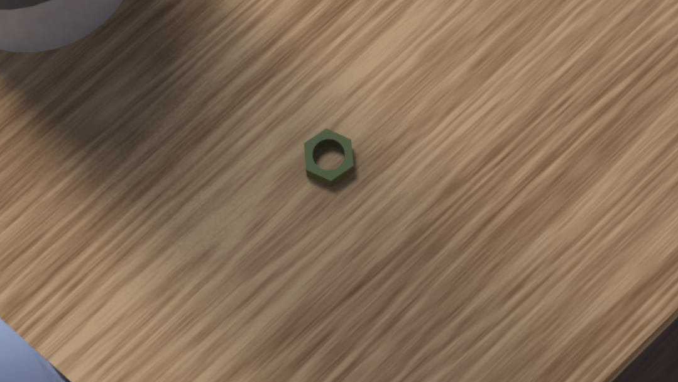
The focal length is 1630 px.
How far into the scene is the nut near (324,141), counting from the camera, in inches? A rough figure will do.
22
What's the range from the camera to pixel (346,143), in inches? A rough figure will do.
22
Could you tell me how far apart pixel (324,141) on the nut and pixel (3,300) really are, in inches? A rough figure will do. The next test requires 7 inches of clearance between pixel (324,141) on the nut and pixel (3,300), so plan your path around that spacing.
5
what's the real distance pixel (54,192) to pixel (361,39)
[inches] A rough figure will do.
5
